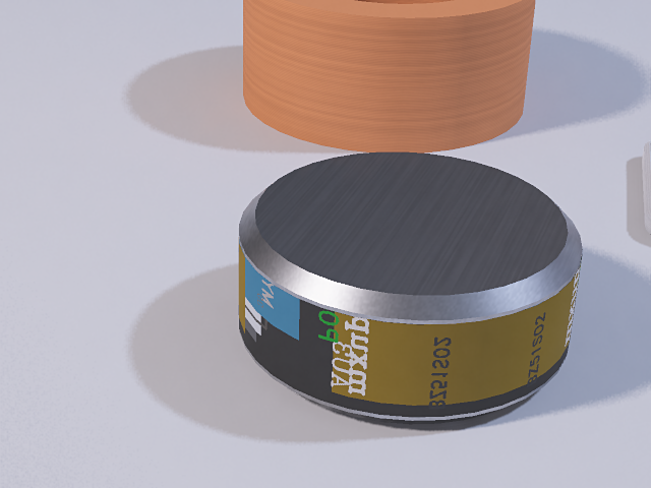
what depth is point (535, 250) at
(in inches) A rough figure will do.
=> 12 inches
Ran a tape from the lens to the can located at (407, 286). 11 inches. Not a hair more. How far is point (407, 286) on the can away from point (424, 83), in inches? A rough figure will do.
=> 6 inches
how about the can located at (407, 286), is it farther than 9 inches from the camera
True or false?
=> true
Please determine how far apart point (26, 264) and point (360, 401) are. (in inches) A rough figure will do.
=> 5 inches
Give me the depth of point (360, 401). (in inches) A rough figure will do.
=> 11 inches
